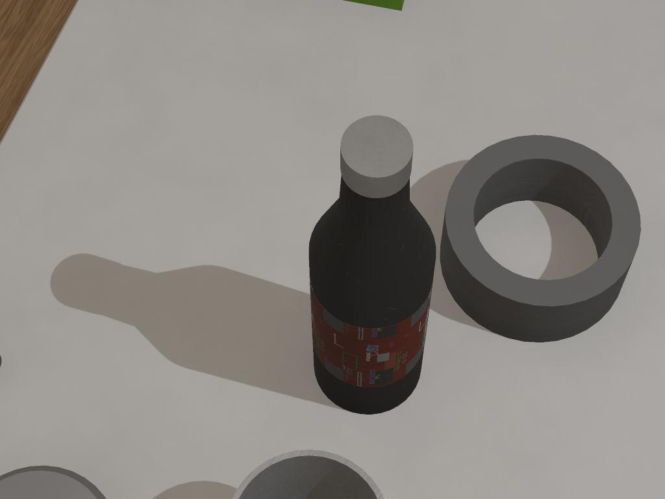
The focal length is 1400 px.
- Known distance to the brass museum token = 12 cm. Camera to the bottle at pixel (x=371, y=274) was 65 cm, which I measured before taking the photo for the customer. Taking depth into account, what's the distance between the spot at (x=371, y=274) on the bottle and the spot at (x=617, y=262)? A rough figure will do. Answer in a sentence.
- I get 19 cm.
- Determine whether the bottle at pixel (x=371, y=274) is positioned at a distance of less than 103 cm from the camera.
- Yes.
